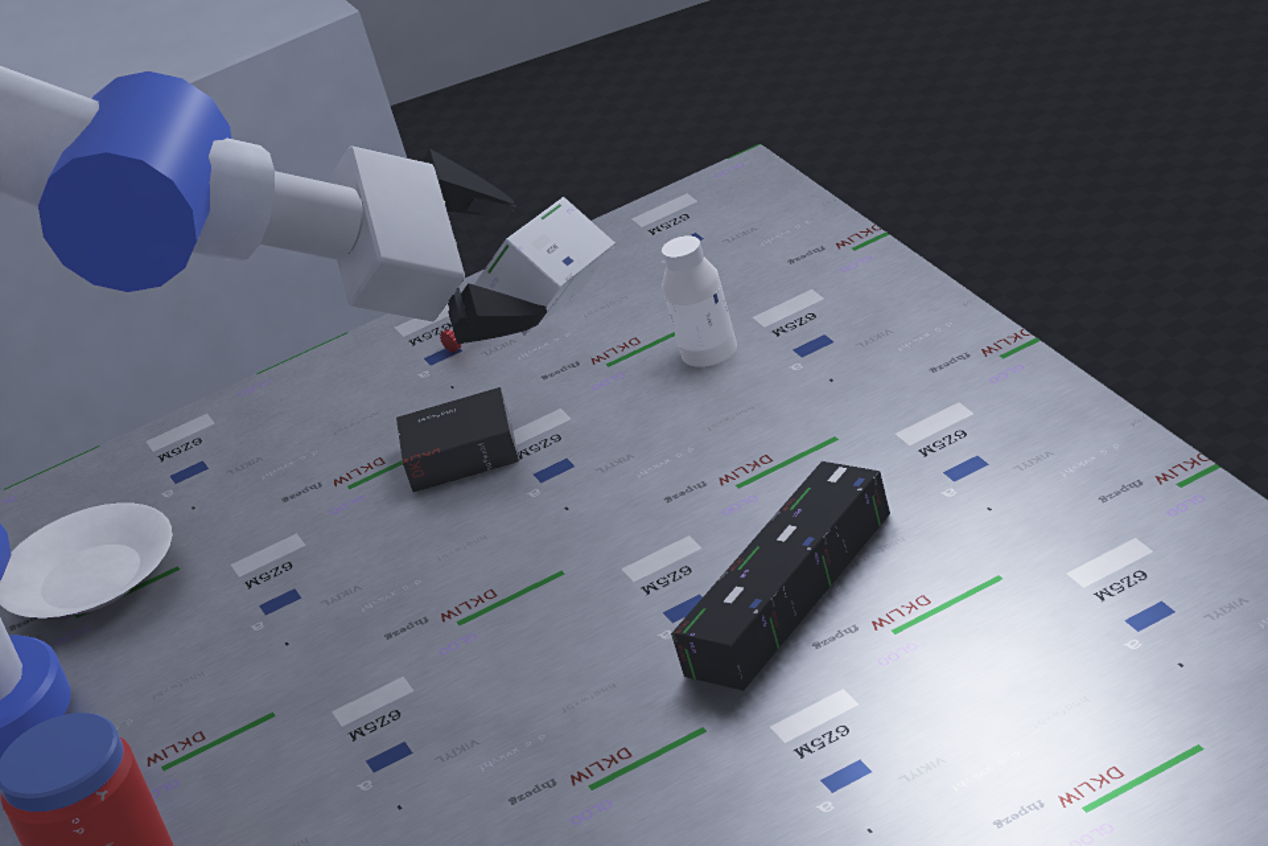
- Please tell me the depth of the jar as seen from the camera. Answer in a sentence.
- That's 1.71 m.
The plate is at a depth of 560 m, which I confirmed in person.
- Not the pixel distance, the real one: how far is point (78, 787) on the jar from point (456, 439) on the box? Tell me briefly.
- ~0.51 m
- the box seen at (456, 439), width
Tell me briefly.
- 0.09 m wide.
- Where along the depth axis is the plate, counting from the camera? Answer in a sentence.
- I think there's been a mix-up: it looks like 2.16 m, not 560 m.
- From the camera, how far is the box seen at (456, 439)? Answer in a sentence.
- Its depth is about 2.12 m.
